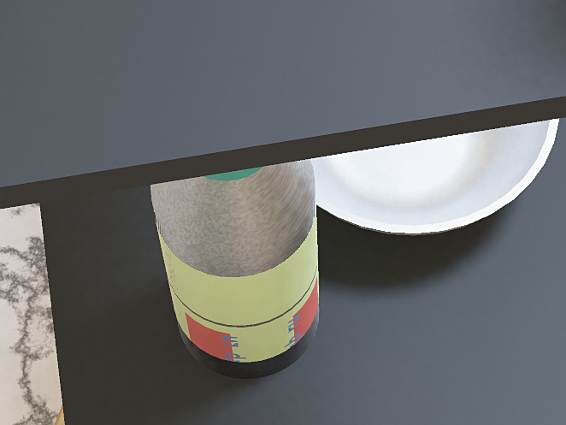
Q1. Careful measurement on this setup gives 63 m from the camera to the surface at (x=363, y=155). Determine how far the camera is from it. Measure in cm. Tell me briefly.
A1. Roughly 62.6 centimeters. The 63 m figure must have the wrong number or unit.

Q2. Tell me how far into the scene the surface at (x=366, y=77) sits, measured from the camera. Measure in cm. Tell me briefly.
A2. Roughly 29.5 centimeters from the viewpoint.

